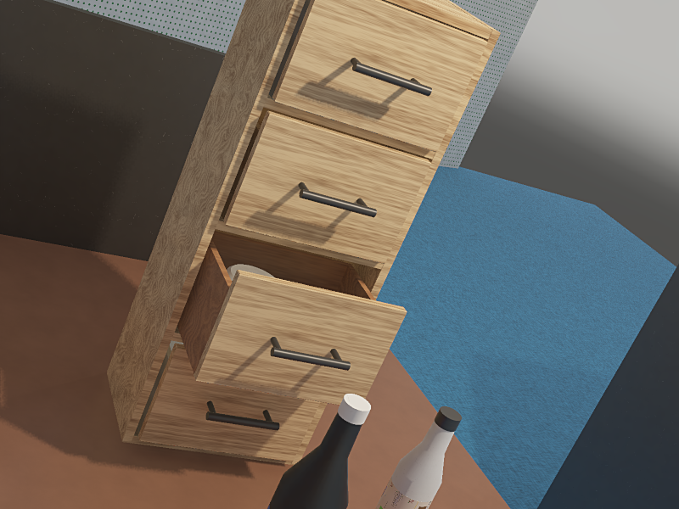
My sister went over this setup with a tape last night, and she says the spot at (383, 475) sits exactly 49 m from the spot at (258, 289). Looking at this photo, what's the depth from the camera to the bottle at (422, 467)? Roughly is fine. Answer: Approx. 127 centimeters
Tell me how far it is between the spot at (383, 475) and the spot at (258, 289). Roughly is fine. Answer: Roughly 49 centimeters. The 49 m figure must have the wrong number or unit.
